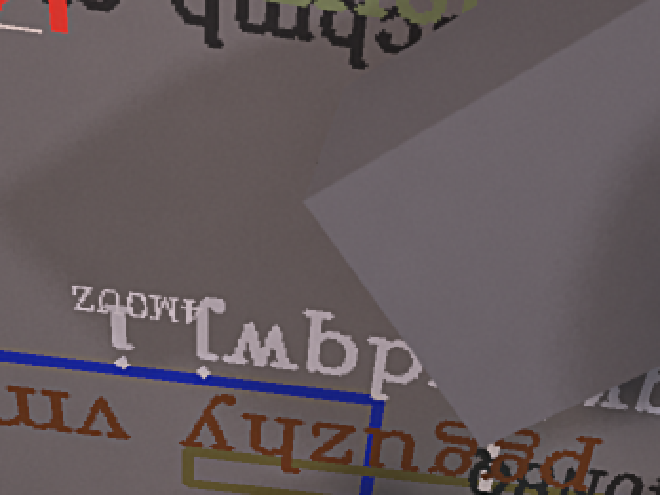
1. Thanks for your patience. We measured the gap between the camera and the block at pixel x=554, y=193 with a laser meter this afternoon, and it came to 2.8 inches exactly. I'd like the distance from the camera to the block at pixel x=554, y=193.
2.8 inches
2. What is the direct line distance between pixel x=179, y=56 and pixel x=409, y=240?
2 inches
